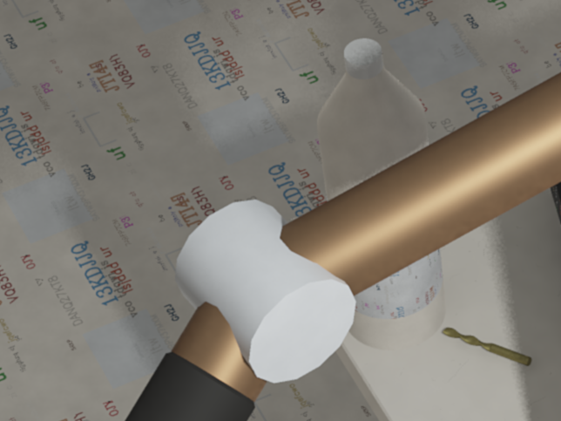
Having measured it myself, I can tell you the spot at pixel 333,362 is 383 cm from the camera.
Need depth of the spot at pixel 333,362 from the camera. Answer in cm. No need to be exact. 383 cm.
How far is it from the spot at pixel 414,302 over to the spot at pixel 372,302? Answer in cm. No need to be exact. 3 cm.
